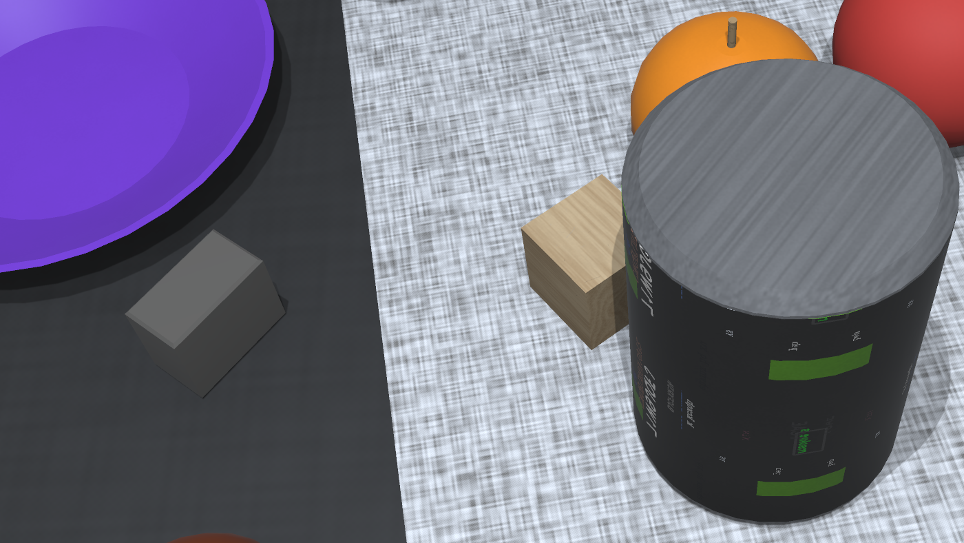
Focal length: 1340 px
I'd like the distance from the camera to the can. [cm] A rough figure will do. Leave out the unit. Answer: 28
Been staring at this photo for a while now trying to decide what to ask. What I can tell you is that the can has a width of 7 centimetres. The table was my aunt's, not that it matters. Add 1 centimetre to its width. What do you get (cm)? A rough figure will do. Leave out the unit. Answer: 8
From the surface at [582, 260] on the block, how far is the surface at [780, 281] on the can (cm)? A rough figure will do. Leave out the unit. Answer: 11
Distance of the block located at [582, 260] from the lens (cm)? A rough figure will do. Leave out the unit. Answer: 38
